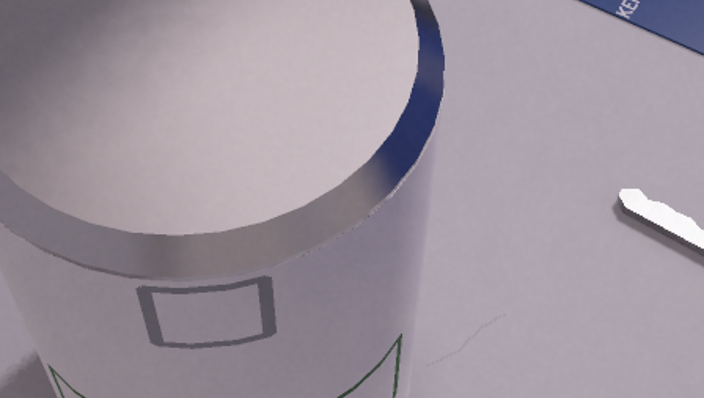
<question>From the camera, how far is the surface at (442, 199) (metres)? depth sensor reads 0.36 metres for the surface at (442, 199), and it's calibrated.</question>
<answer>The camera is 0.36 metres from the surface at (442, 199).</answer>
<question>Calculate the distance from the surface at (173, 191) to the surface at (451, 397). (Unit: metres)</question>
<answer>It comes to 0.147 metres.</answer>
